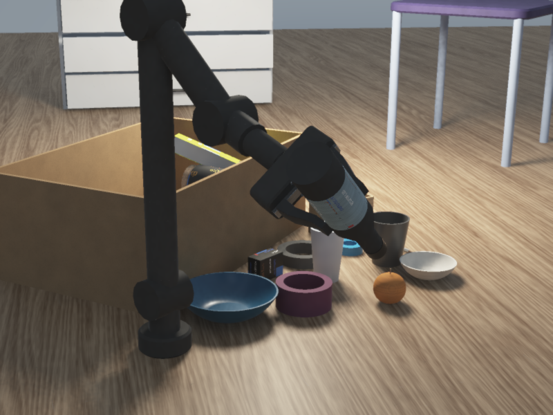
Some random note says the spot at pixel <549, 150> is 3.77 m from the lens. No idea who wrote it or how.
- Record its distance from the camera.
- 2.79 m
